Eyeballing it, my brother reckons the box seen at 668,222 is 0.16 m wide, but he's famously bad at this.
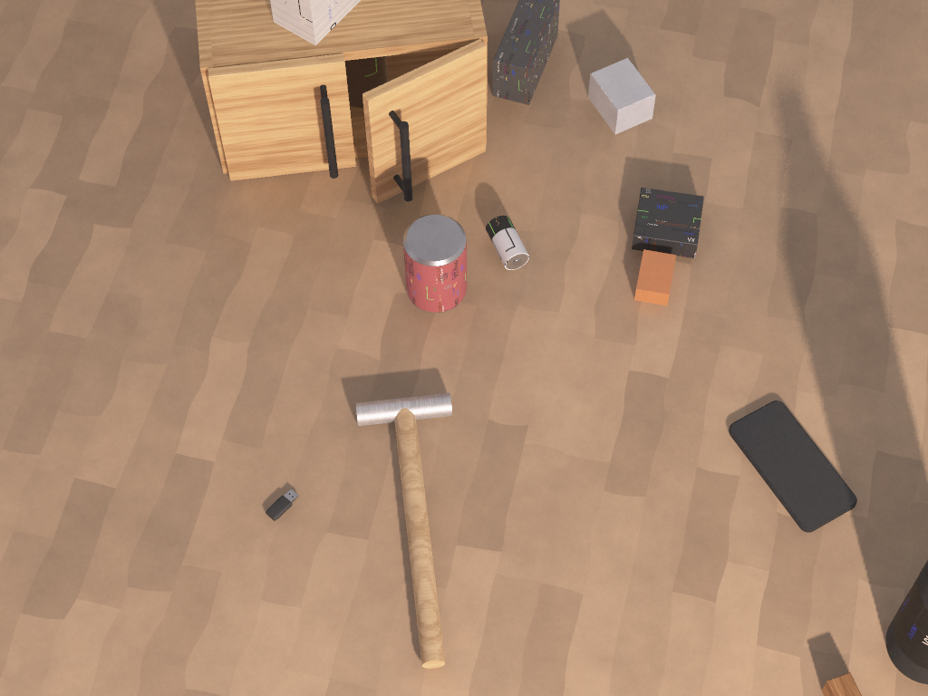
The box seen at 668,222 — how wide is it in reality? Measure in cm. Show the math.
Distance from the camera ≈ 202.3 cm
Edges: (636, 218), (698, 227)
Size in pixels = √((698 − 636)² + (227 − 218)²) = 63 px
Focal length ≈ 1640 px
Physical size = distance from the camera × size in pixels / focal length = 202.3 × 63 / 1640 = 7.8 cm
